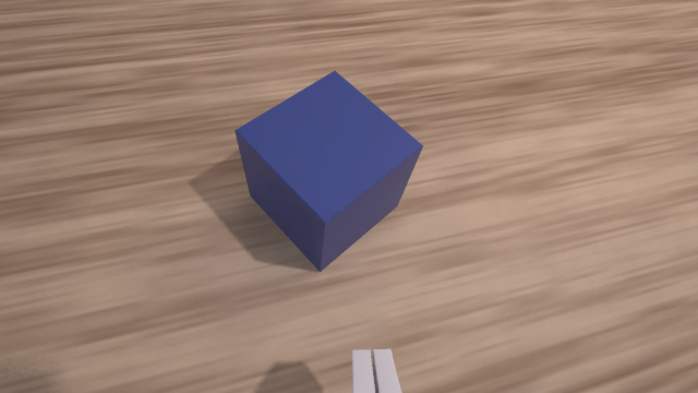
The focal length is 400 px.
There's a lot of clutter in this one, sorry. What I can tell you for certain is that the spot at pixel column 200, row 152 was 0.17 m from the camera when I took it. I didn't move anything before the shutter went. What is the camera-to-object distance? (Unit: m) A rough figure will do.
0.17 m

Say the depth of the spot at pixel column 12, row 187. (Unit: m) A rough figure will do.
Approx. 0.15 m

